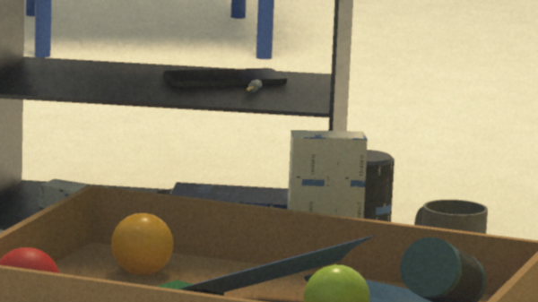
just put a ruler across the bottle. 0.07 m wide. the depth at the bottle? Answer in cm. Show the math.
Physical size ≈ 7.0 cm, as given
Endpoints: (430, 300), (456, 247)
Size in the image = √((456 − 430)² + (300 − 247)²) = 59 px
Focal length ≈ 2650 px
Distance = focal length × physical size / size in the image = 2650 × 7.0 / 59 = 314.4 cm
